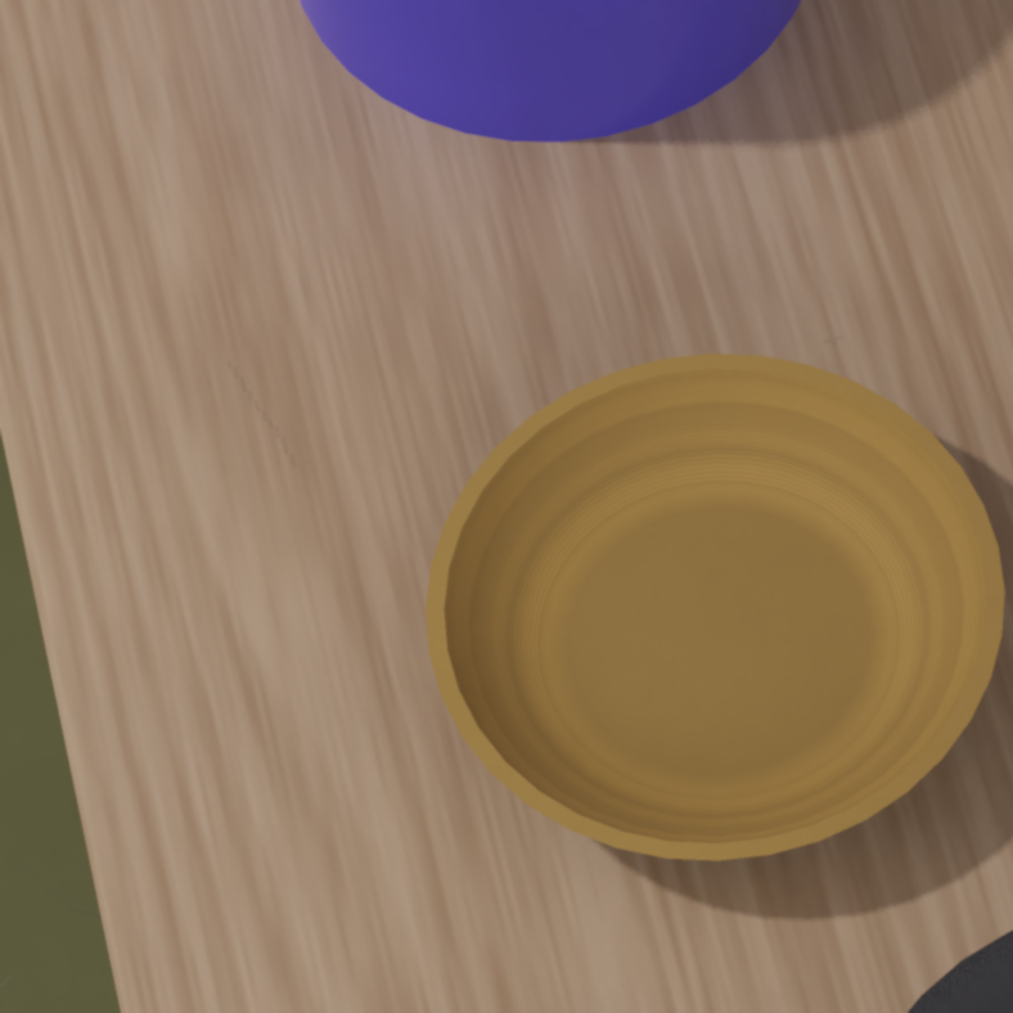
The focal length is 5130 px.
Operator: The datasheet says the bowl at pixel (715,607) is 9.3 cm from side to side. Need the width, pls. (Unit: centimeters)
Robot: Using the given value, 9.3 cm.
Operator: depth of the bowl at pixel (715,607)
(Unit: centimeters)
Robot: The depth is 84.2 cm.
